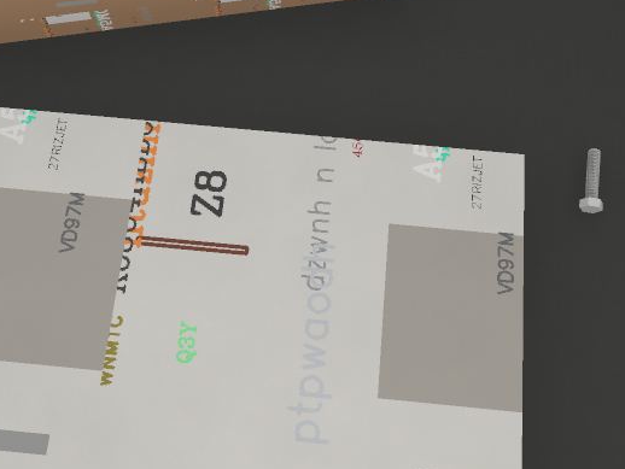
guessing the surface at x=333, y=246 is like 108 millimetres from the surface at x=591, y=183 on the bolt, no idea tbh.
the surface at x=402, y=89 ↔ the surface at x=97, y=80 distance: 127 millimetres
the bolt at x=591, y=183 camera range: 350 millimetres
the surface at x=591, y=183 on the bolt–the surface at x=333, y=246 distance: 107 millimetres
